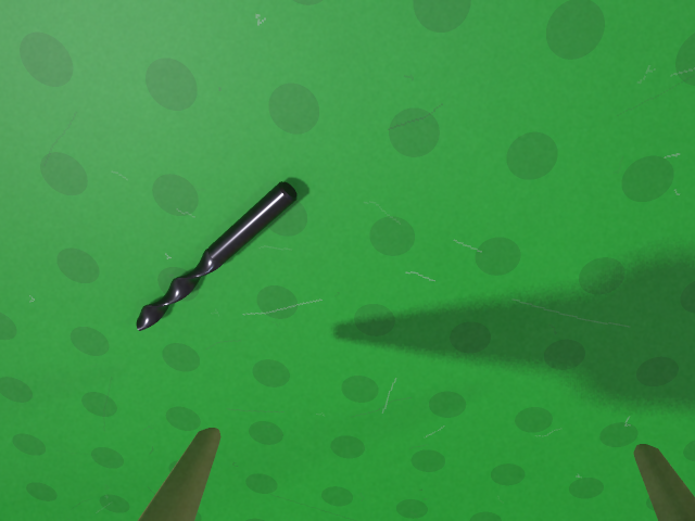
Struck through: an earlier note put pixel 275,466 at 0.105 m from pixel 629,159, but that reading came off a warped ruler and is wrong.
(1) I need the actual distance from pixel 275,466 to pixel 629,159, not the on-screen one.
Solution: 0.155 m
